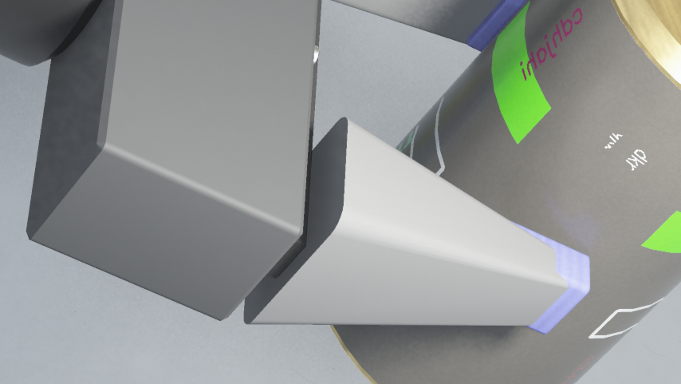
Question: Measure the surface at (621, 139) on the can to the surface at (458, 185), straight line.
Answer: approx. 4.5 cm

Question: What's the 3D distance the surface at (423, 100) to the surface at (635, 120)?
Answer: approx. 120.2 cm

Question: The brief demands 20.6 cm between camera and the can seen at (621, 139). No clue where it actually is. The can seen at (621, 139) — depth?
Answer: approx. 66.1 cm

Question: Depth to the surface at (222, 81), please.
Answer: approx. 63.9 cm

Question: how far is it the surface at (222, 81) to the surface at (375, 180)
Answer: approx. 3.6 cm

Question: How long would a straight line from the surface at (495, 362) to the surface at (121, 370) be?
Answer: approx. 107.2 cm

